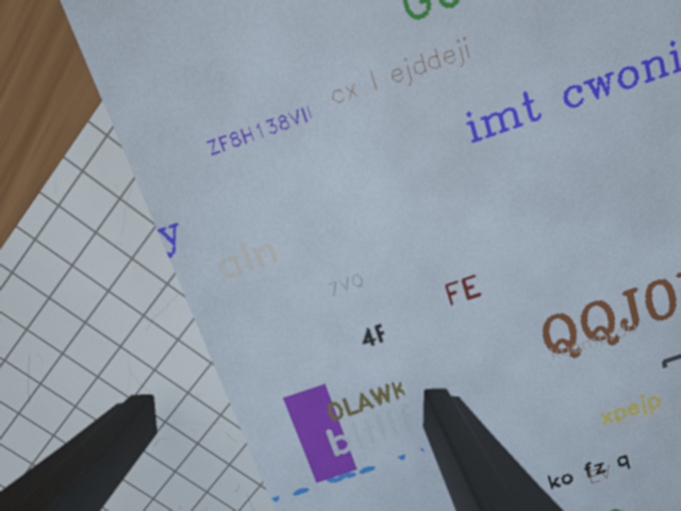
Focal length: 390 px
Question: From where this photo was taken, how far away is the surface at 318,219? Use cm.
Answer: 10.6 cm

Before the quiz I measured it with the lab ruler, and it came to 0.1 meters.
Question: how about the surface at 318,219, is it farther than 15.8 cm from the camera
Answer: no

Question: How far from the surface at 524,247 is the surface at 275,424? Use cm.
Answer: 8.4 cm

